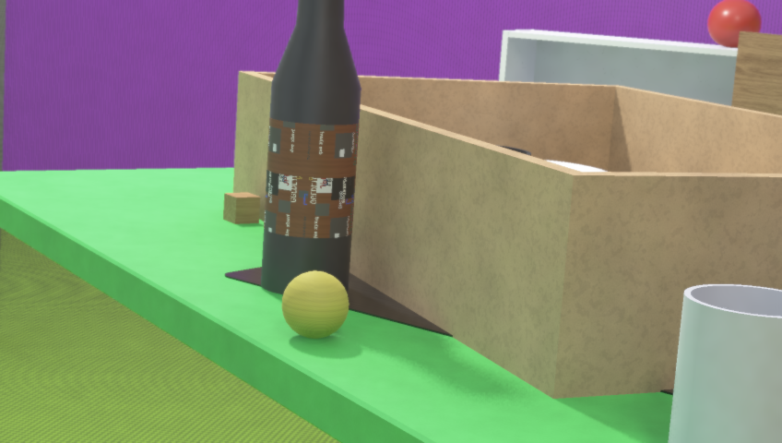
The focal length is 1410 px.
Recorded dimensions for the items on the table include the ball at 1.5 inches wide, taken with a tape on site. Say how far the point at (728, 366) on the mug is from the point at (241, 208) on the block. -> Around 24.5 inches
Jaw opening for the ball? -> 1.5 inches
